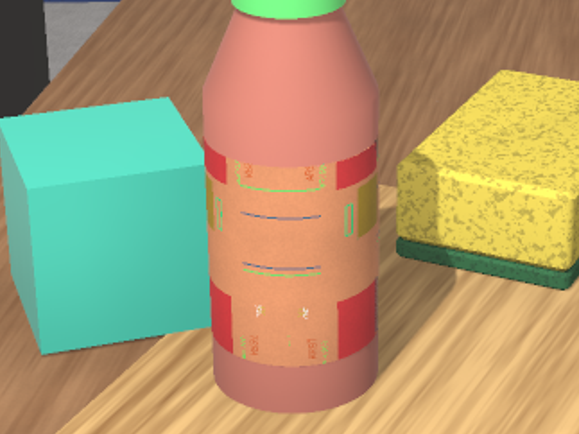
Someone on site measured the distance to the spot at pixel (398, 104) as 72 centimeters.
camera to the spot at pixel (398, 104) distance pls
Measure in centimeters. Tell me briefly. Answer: 72 centimeters, going by the figure you gave.
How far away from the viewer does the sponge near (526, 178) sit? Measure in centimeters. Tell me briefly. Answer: The depth is 57.6 centimeters.
